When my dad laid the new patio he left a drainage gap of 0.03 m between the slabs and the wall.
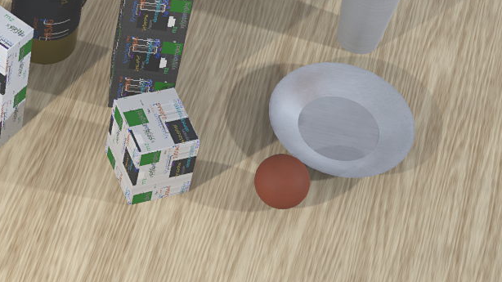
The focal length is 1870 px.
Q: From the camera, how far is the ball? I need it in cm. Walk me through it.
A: Physical size ≈ 5.5 cm
Edges: (254, 181), (309, 181)
Size in pixels = 309 − 254 = 55 px
Depth = focal length × physical size ÷ size in pixels = 1870 × 5.5 ÷ 55 = 187.0 cm
